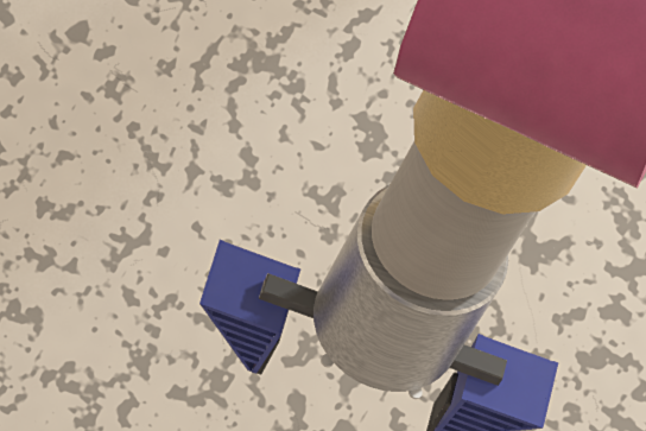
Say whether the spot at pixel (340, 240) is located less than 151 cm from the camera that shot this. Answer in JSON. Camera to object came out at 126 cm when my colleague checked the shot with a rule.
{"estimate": true}
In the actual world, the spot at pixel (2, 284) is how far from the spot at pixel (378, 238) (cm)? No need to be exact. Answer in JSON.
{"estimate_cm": 39}
